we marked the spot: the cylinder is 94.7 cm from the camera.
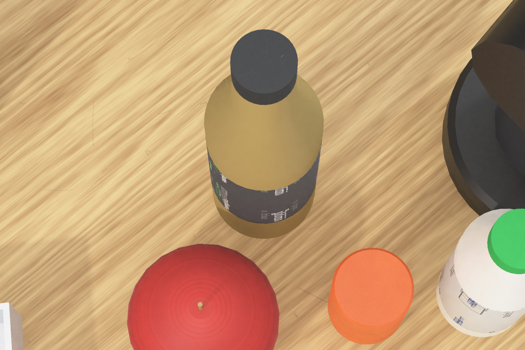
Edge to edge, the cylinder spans 5 cm.
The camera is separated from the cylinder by 94.7 cm.
